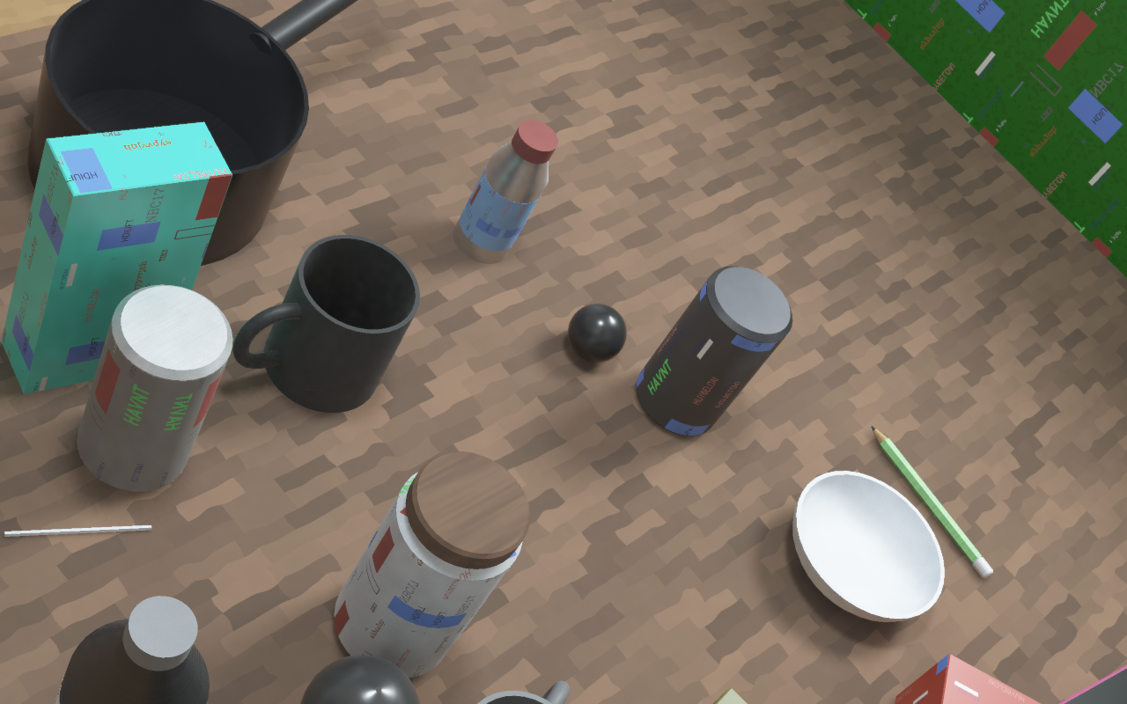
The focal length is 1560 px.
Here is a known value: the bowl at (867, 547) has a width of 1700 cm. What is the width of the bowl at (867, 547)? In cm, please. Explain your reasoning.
1700 cm can't be right, so I'll go by the picture.
Distance from the camera ≈ 109.9 cm
Edges: (805, 487), (927, 609)
Span in pixels = √((927 − 805)² + (609 − 487)²) = 173 px
Physical span = distance from the camera × span in pixels ÷ focal length = 109.9 × 173 ÷ 1560 = 12.2 cm
